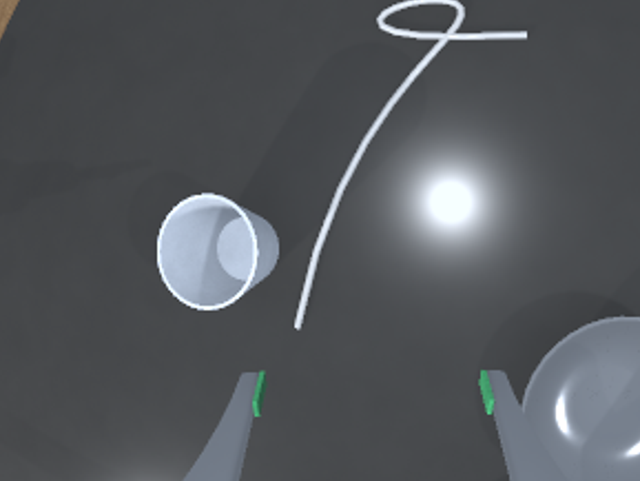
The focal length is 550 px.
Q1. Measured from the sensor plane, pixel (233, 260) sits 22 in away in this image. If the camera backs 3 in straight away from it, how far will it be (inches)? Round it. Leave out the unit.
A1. 25

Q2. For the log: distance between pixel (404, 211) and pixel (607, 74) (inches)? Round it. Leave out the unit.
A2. 9

